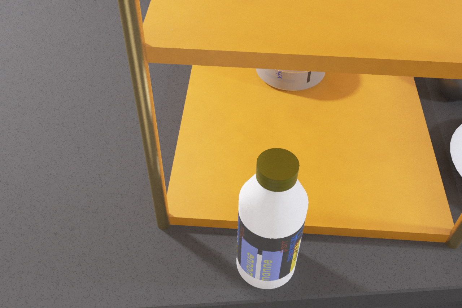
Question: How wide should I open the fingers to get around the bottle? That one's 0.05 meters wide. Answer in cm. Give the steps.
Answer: Physical span = 5.0 cm (your figure)
Answer: 5.0 cm
